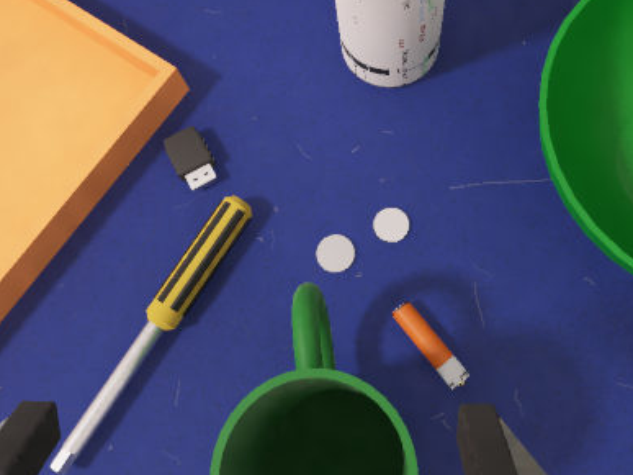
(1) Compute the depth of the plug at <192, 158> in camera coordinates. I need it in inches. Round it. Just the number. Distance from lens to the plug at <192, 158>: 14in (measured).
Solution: 14
